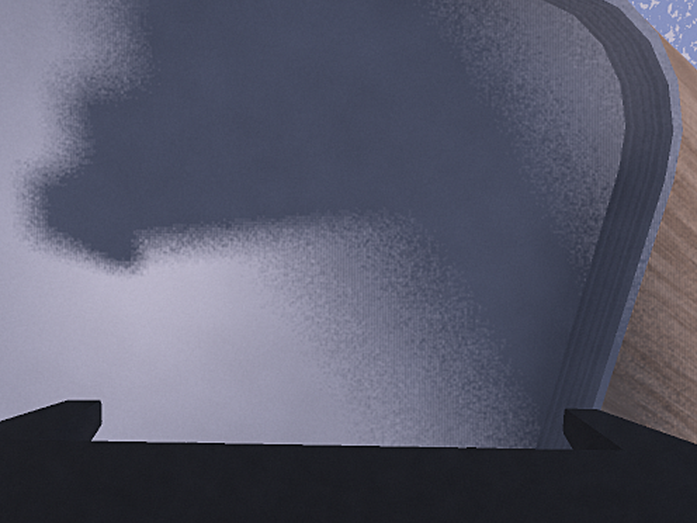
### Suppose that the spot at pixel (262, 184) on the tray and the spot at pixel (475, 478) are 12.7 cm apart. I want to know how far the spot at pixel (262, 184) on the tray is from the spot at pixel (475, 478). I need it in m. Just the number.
0.127

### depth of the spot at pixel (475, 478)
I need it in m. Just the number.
0.069

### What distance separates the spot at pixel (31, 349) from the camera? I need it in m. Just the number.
0.181

